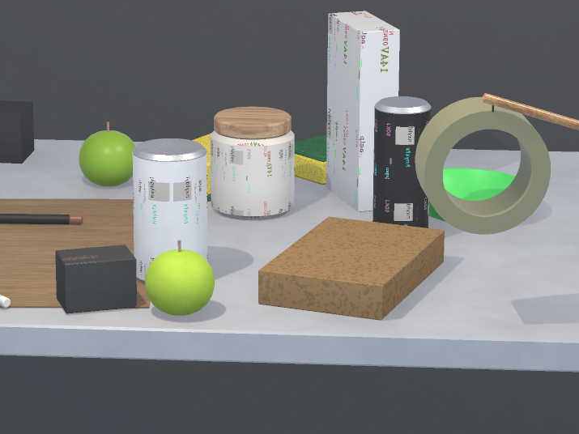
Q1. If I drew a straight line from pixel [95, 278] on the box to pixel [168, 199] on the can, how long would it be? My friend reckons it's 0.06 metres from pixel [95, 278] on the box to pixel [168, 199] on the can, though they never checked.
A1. 0.1 metres.

